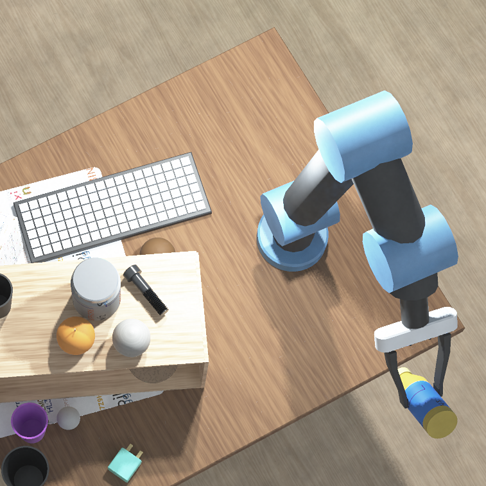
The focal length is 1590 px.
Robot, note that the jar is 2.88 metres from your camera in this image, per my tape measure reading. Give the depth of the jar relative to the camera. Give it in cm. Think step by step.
Distance from the camera: about 288.0 cm (given)
So the depth is 288.0 cm.
